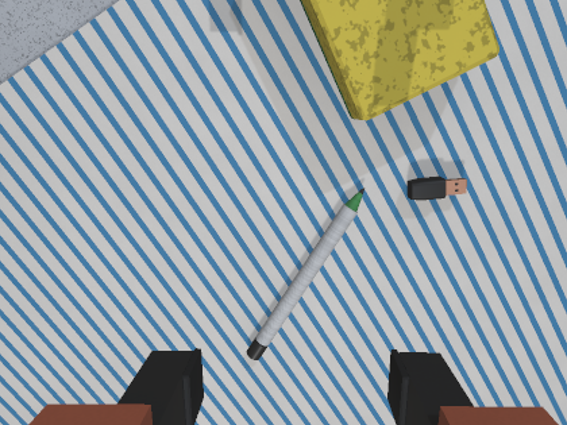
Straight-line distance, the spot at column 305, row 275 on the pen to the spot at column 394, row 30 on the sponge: 13.2 cm.
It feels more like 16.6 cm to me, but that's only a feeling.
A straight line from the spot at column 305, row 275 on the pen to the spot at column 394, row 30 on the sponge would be 13.2 cm long.
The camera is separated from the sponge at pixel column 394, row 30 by 17.2 cm.
